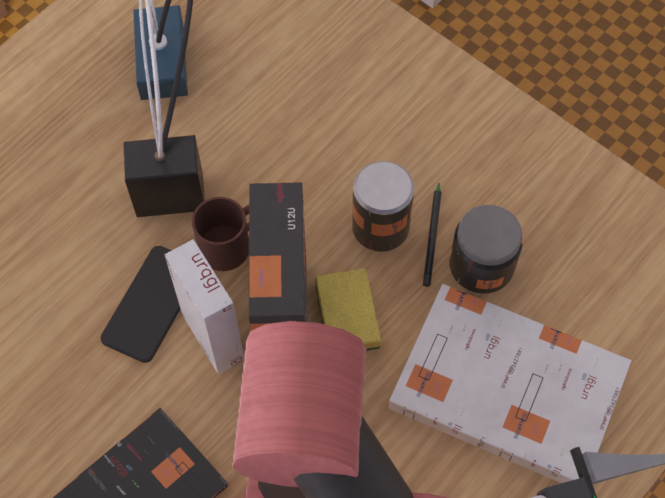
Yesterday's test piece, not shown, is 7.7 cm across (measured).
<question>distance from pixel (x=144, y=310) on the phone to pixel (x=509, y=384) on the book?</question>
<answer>About 45.5 cm</answer>
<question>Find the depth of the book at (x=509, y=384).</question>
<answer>About 139.9 cm</answer>
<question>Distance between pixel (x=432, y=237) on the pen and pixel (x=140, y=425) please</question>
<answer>About 43.3 cm</answer>
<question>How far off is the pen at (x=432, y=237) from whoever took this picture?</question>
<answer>About 150.5 cm</answer>
